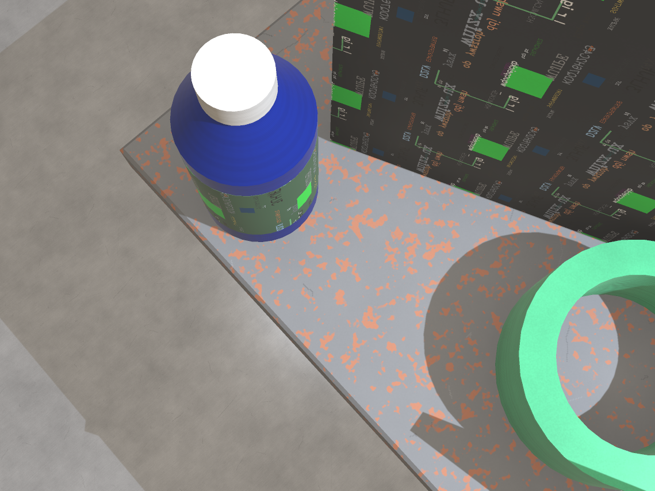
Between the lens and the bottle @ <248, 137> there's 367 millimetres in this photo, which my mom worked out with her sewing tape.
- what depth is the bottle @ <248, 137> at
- Using the given value, 367 millimetres.
